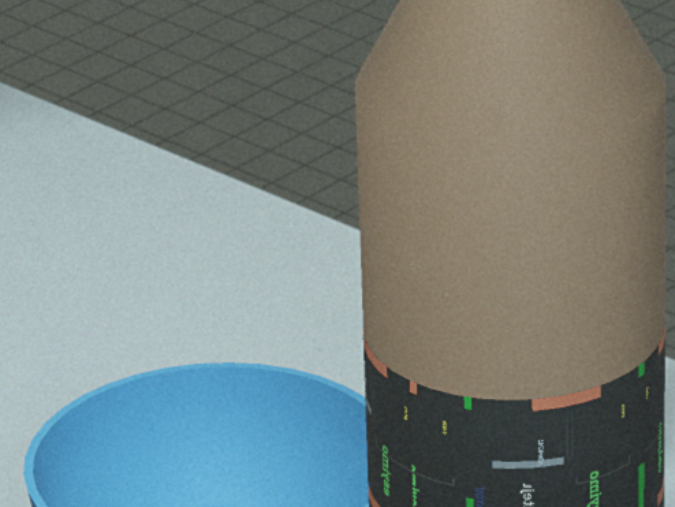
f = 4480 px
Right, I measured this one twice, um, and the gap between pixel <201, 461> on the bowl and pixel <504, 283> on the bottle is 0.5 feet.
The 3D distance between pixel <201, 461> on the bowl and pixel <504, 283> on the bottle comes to 0.5 feet.
